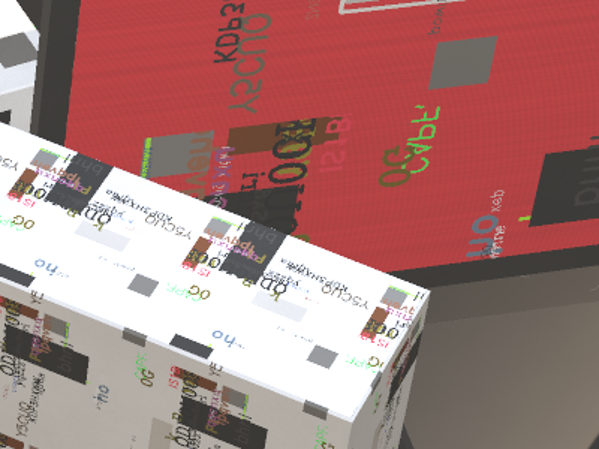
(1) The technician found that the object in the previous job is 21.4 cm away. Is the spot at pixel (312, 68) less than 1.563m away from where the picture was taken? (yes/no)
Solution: yes
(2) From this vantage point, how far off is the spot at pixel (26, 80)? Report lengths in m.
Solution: 1.43m
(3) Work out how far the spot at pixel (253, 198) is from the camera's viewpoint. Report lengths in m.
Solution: 1.247m
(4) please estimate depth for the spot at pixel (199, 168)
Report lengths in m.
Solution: 1.23m
